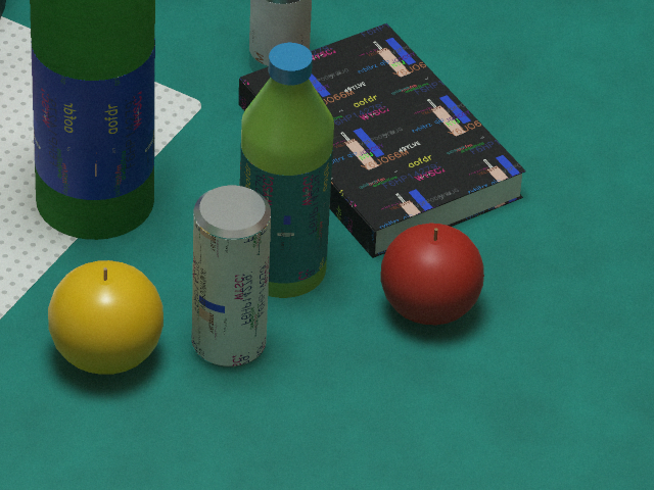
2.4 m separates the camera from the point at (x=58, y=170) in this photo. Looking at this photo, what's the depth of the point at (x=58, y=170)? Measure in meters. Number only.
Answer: 2.4
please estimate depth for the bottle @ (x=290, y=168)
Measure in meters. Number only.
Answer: 2.31
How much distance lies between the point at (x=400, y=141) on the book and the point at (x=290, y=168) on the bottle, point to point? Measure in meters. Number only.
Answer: 0.19
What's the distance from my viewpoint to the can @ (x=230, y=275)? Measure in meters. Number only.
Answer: 2.28
